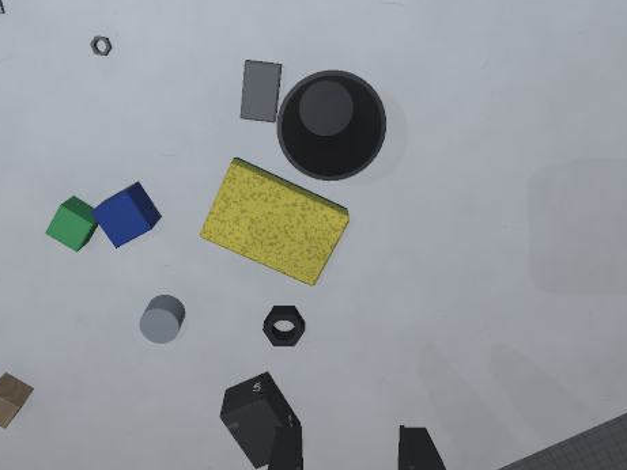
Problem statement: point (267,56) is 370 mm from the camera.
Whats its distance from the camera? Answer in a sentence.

Point (267,56) is at a depth of 370 mm.

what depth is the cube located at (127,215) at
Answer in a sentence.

Seen from the camera, the cube located at (127,215) lies at a depth of 374 mm.

